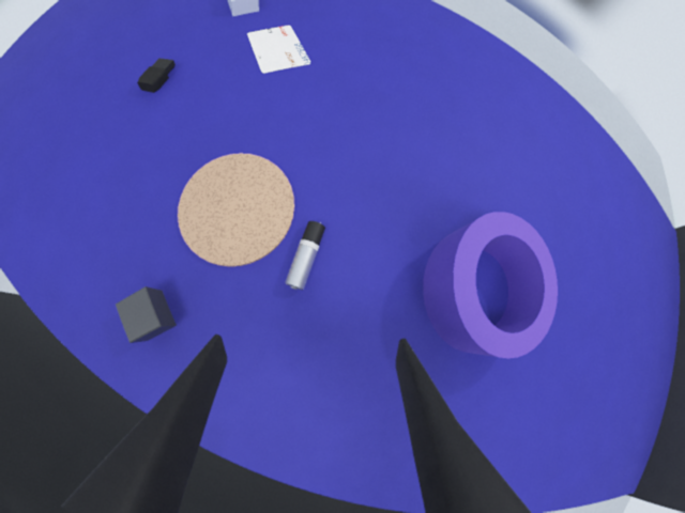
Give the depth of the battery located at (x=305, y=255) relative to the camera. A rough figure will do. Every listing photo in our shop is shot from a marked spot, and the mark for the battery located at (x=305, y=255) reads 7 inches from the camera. 7 inches
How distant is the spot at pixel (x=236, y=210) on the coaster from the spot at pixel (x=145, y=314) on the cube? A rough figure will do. roughly 4 inches
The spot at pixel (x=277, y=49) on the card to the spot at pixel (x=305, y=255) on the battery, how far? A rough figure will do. roughly 8 inches
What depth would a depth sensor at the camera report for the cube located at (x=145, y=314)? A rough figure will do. roughly 5 inches
